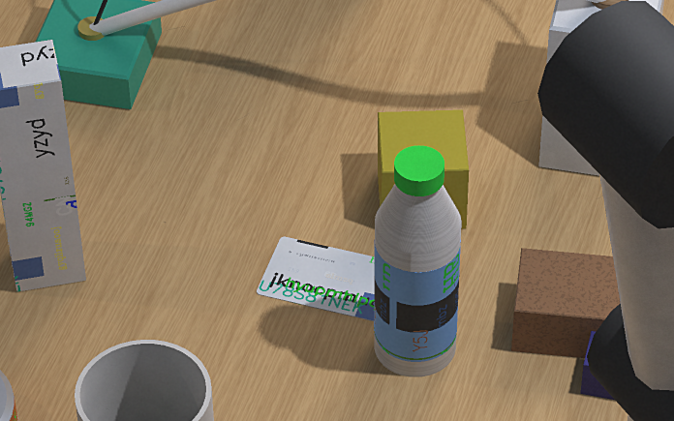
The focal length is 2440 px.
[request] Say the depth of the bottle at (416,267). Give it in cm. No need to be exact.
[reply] 148 centimeters
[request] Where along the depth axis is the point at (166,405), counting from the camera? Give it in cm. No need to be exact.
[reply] 147 centimeters
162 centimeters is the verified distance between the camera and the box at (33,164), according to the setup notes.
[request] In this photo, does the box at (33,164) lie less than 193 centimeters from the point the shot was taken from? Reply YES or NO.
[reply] YES
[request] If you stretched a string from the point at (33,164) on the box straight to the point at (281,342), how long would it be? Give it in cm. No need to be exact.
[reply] 21 centimeters
